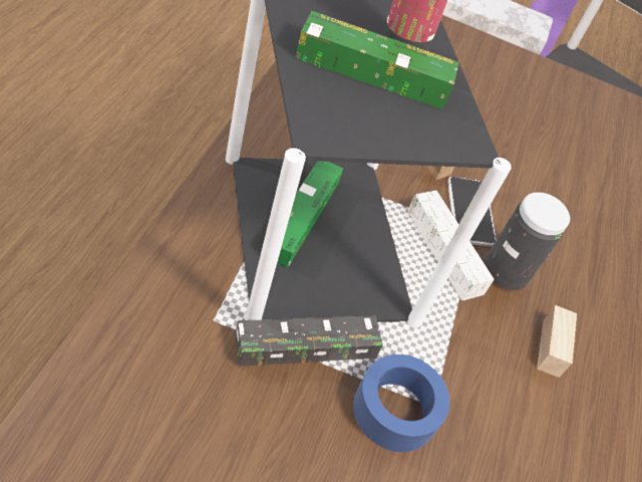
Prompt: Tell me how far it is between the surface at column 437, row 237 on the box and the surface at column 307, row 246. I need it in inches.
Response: Around 8 in.

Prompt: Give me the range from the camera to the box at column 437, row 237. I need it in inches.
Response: The depth is 44.8 in.

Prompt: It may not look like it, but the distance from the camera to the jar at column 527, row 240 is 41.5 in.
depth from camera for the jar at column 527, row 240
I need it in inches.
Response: 41.5 in.

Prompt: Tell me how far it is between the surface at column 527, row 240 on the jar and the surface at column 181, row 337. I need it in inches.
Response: I get 19.8 in.

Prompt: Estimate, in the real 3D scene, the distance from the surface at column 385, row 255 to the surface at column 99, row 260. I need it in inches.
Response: 41.1 in

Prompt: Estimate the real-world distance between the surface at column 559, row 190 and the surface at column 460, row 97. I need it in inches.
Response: It comes to 20.4 in.

